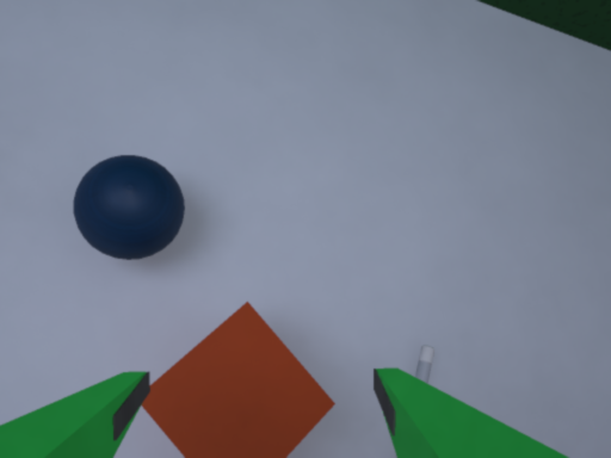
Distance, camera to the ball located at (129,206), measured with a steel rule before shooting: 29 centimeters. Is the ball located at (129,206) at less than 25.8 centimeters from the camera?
No.
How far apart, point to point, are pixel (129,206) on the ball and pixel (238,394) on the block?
12.4 centimeters.
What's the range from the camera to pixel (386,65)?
47 centimeters.
